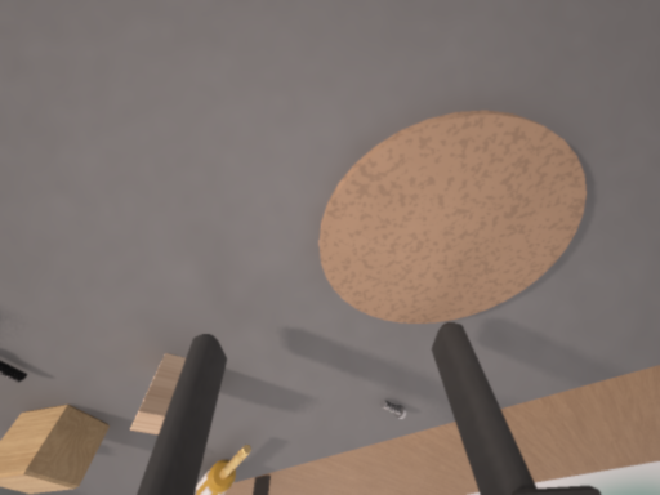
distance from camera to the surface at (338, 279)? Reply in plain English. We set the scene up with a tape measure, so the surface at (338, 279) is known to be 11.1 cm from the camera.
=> You said it's 11.1 cm.
